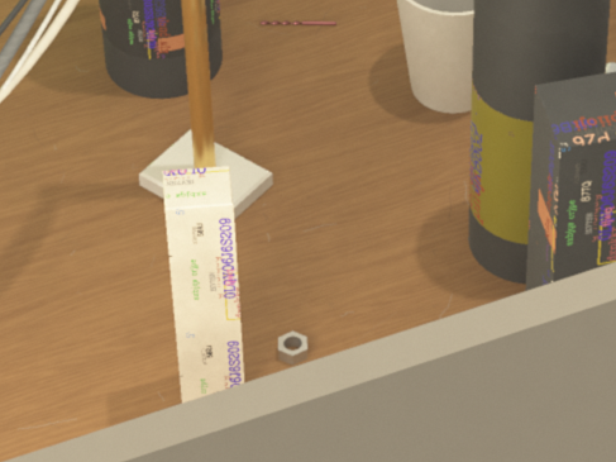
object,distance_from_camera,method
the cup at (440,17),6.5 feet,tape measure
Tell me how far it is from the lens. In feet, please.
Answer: 6.5
